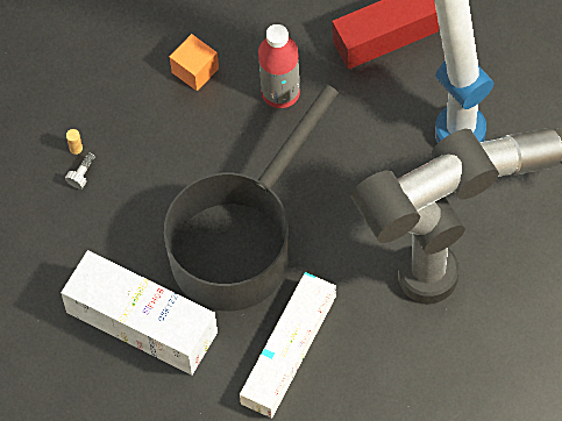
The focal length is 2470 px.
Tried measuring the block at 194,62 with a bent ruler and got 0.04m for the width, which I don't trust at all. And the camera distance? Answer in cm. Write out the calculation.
True span ≈ 6.0 cm
Edge pixels: (179, 48), (210, 77)
Span in the image = √((210 - 179)² + (77 - 48)²) = 42 px
Depth = focal length · true span / span in the image = 2470 · 6.0 / 42 = 352.9 cm
